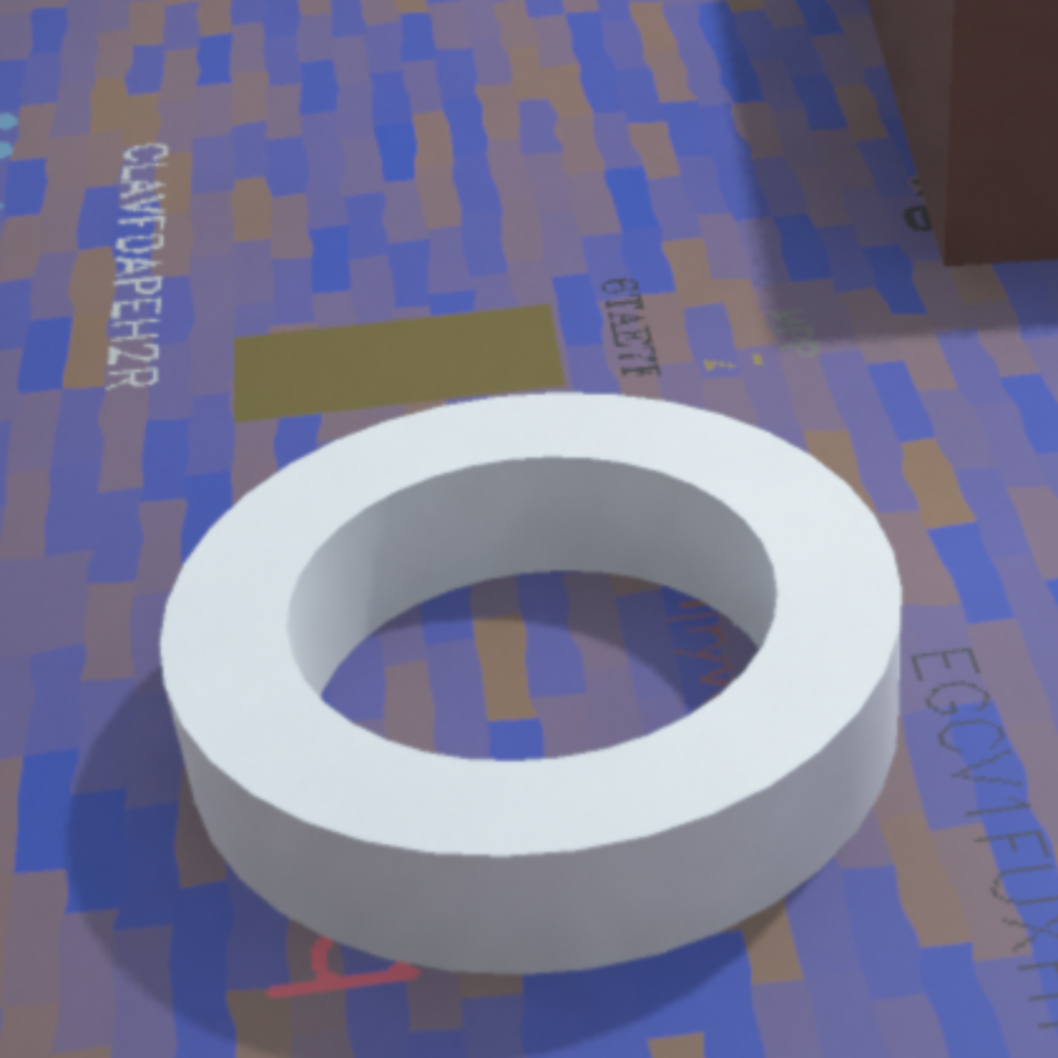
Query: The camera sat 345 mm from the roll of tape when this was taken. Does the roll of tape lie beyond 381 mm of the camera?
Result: No
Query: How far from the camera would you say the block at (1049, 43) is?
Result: 481 mm
